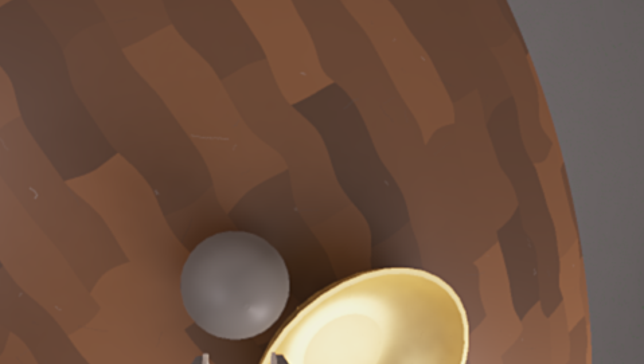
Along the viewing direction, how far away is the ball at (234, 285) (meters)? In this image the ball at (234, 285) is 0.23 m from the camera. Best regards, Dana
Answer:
0.23 m
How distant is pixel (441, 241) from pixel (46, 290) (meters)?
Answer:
0.323 m
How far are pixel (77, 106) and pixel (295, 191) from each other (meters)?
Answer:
0.163 m
